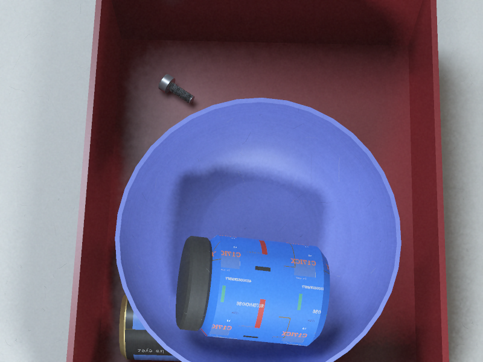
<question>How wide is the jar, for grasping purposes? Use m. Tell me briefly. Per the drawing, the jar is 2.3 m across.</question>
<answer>I think there's been a mix-up: it looks like 0.068 m, not 2.3 m.</answer>
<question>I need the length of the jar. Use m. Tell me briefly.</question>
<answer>0.106 m end to end.</answer>
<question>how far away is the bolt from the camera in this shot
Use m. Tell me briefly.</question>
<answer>Looks like 0.896 m.</answer>
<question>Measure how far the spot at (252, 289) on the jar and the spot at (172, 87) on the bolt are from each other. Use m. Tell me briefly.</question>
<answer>Somewhere around 0.265 m.</answer>
